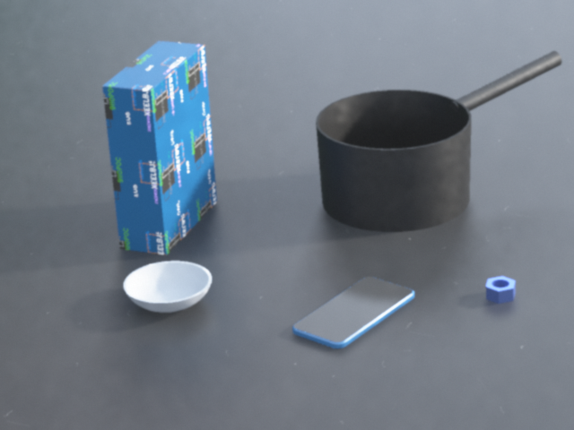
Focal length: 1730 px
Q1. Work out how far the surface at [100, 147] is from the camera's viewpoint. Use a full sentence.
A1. The range from the camera to the surface at [100, 147] is 8.1 ft.

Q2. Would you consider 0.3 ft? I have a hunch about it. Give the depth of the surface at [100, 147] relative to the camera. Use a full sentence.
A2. The camera is separated from the surface at [100, 147] by 8.1 ft.

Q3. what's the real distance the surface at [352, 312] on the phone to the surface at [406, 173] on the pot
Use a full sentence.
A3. In the real scene, the surface at [352, 312] on the phone and the surface at [406, 173] on the pot are separated by 0.8 ft, point to point.

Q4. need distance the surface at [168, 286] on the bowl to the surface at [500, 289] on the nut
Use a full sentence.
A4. Taking depth into account, the surface at [168, 286] on the bowl and the surface at [500, 289] on the nut are 1.3 ft apart.

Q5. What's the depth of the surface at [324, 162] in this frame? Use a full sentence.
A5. The scene depth at the surface at [324, 162] is 7.2 ft.

